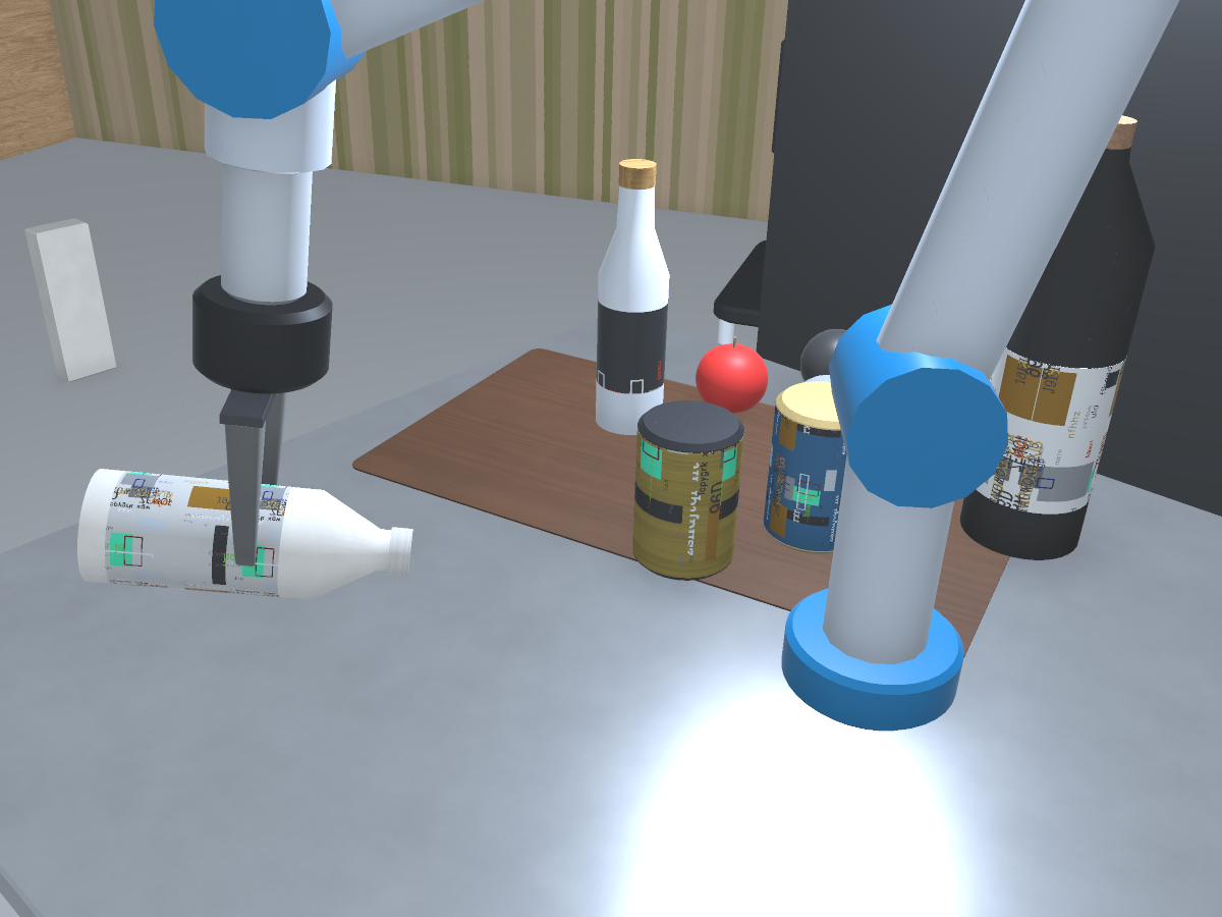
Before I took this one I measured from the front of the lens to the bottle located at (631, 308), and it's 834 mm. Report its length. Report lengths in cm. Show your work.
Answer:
Distance from the camera = 83.4 cm (from the question)
Endpoints: (630, 434), (636, 159)
Apparent size = √((636 − 630)² + (434 − 159)²) = 275 px
Focal length ≈ 1150 px
Physical size = distance from the camera × apparent size ÷ focal length = 83.4 × 275 ÷ 1150 = 19.9 cm
